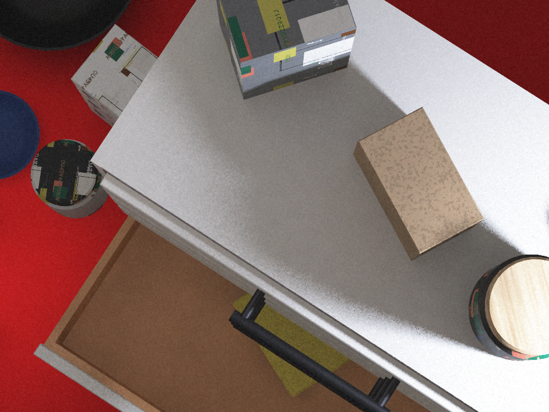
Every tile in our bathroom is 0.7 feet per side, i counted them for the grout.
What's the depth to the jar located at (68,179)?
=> 5.9 feet.
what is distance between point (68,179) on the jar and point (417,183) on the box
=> 1.7 feet.
